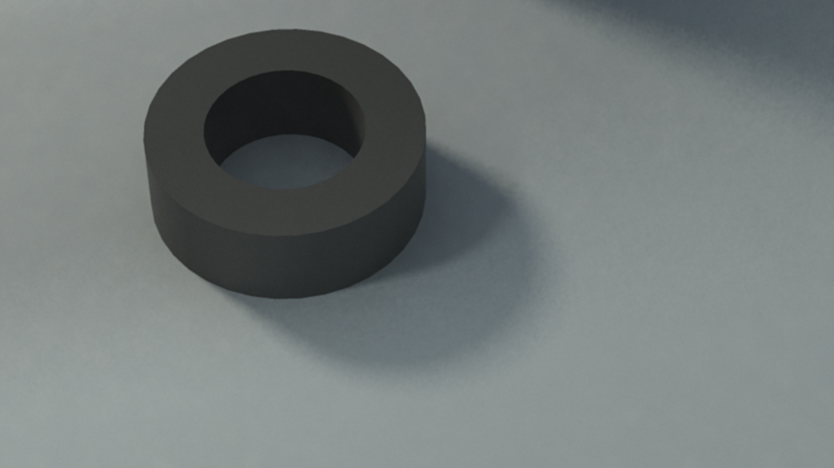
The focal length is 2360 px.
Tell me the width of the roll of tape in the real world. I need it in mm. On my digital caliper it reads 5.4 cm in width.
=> 54
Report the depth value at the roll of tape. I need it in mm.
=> 446
